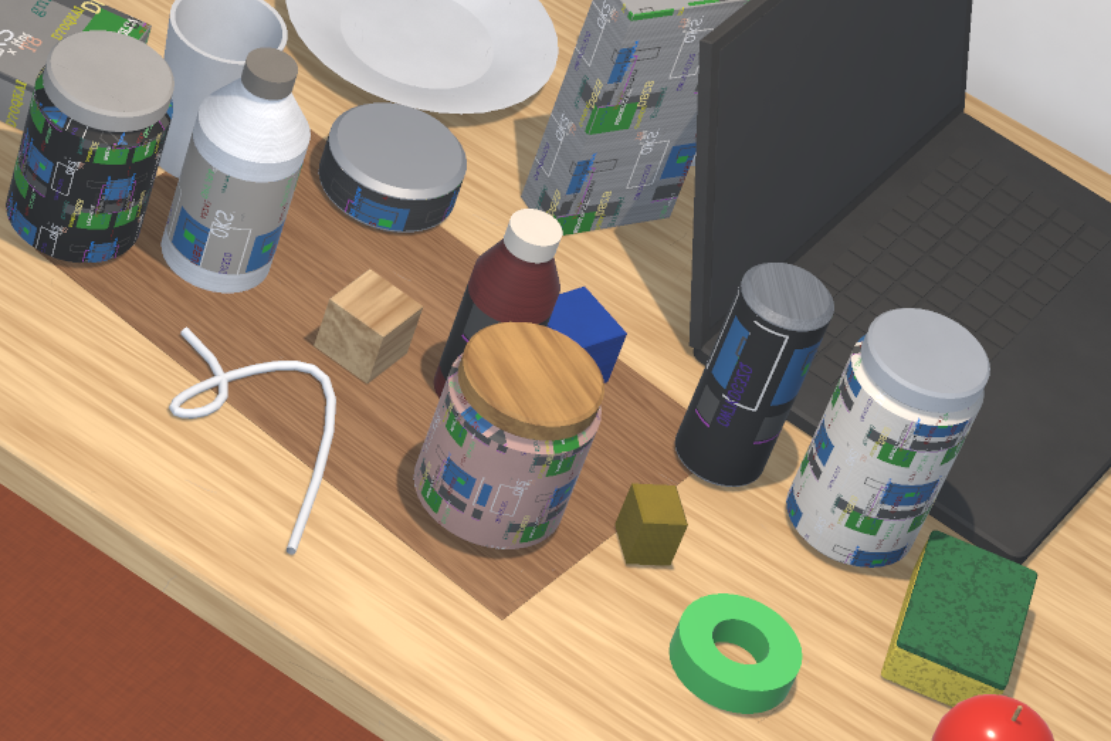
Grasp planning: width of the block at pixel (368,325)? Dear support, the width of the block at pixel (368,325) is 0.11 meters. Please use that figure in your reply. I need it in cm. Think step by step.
True size ≈ 11.0 cm (given)
No estimate is needed, so the answer is 11.0 cm.
